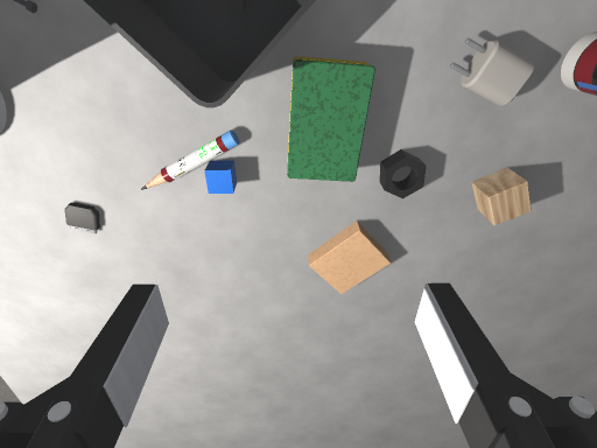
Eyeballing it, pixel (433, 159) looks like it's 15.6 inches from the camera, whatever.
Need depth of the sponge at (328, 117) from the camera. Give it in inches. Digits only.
10.7
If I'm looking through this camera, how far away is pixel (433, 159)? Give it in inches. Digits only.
12.9
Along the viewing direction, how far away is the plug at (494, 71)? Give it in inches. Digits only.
10.2
